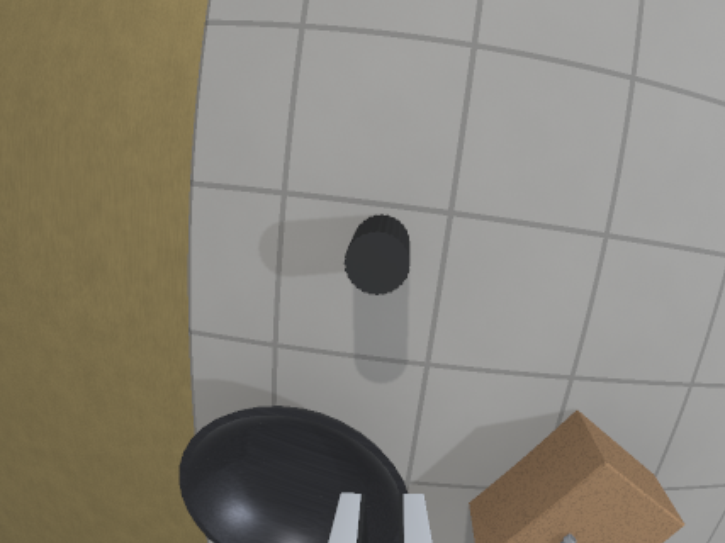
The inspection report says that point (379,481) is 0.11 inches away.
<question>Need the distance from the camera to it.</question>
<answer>0.11 inches can't be right. It looks like about 7.5 inches.</answer>
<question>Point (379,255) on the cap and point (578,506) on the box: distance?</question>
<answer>4.4 inches.</answer>
